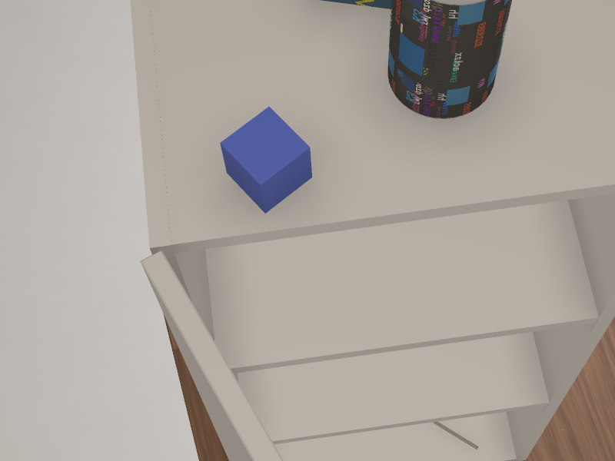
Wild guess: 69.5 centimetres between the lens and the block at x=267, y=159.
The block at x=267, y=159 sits 61.6 centimetres from the camera.
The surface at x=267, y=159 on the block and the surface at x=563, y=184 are 17.6 centimetres apart.
